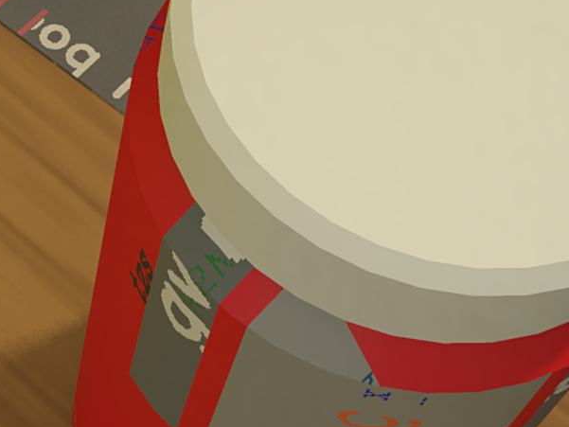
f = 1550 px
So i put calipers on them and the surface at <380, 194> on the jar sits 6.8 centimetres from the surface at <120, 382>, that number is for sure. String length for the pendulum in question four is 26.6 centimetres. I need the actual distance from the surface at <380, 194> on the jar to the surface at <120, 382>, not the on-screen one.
6.8 centimetres
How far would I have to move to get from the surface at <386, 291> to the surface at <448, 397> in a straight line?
~2.1 centimetres
